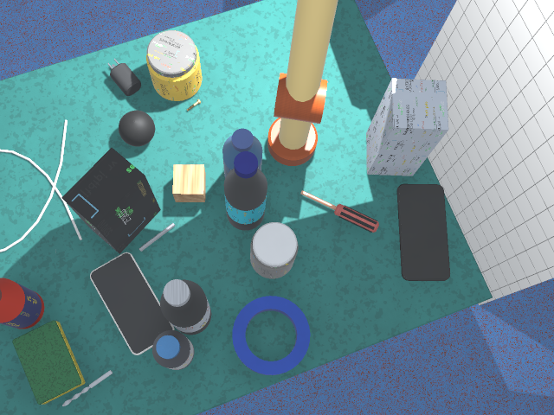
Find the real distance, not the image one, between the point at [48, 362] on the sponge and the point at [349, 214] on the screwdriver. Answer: 493 mm
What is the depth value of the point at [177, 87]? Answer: 1027 mm
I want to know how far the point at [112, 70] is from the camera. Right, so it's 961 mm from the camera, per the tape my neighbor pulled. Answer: 961 mm
